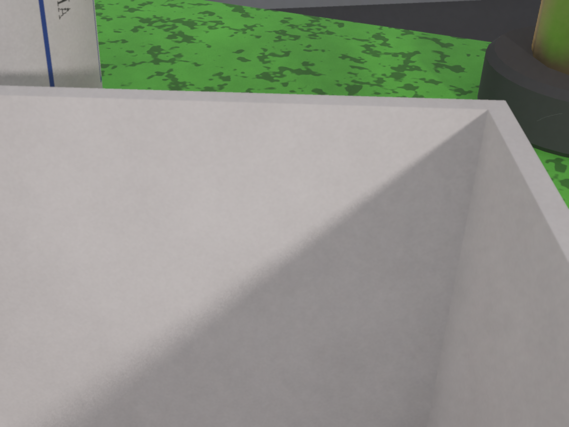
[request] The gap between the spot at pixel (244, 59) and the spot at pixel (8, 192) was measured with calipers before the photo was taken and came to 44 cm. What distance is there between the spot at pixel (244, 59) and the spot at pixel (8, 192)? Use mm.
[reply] 440 millimeters
